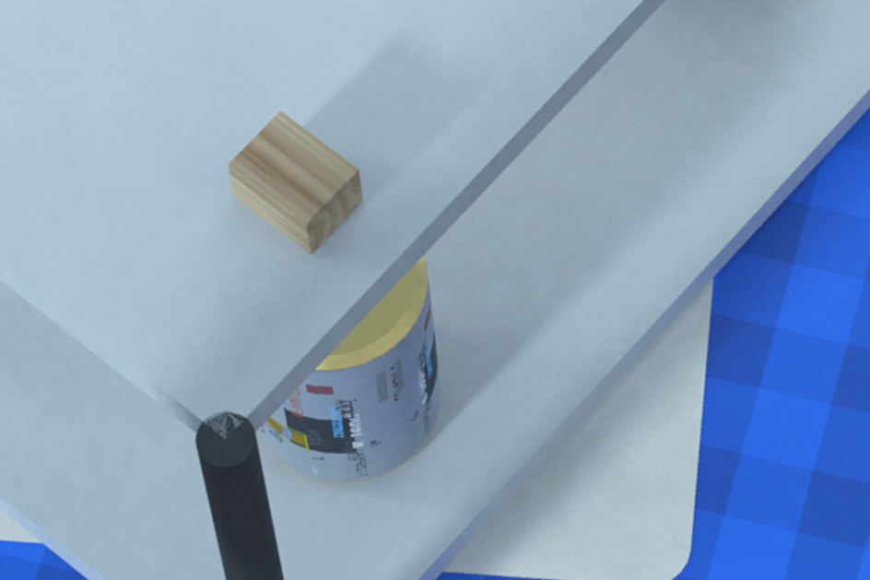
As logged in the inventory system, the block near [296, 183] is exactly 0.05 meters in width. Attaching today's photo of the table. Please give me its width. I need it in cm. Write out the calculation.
Actual span ≈ 5.0 cm (your figure)
Answer: 5.0 cm
